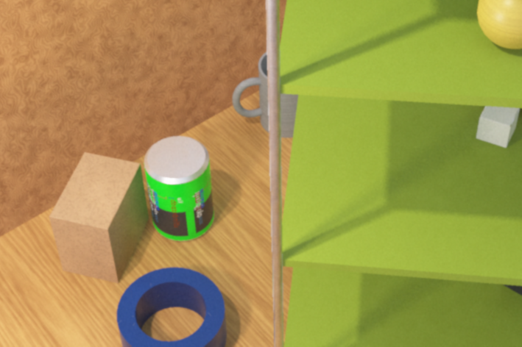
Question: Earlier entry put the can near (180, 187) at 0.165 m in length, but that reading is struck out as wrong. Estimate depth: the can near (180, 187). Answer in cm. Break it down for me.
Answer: Physical size ≈ 12.5 cm
Edge pixels: (173, 137), (187, 239)
Size in pixels = sqrt((187 - 173)^2 + (239 - 137)^2) = 103 px
Focal length ≈ 1050 px
Distance = focal length * physical size / size in pixels = 1050 * 12.5 / 103 = 127.4 cm
